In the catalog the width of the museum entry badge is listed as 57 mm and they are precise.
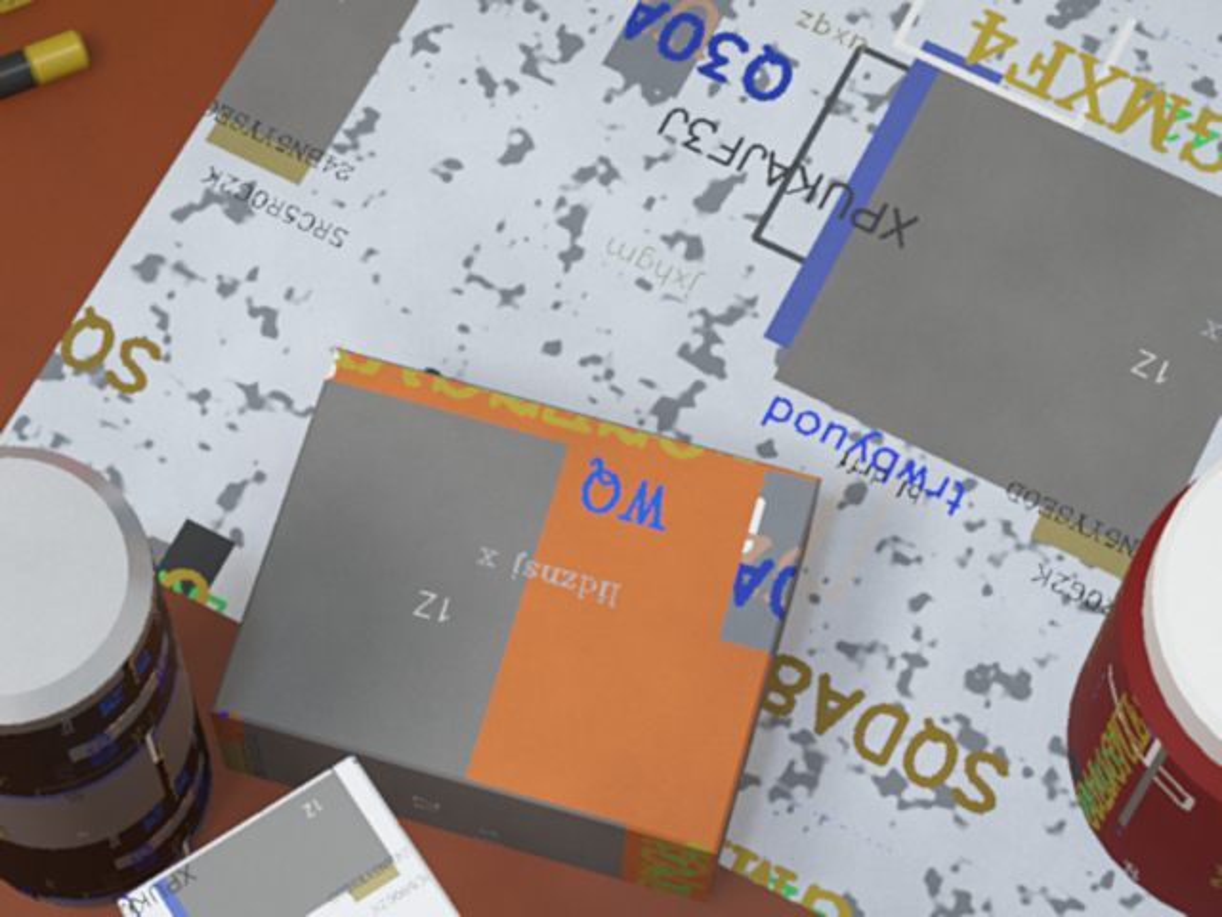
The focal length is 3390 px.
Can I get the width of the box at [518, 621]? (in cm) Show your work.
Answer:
Depth ~ 69.9 cm
Edge pixels: (266, 551), (764, 691)
Span in the image = sqrt((764 - 266)**2 + (691 - 551)**2) = 517 px
Actual span = depth * span in the image / focal length = 69.9 * 517 / 3390 = 10.7 cm
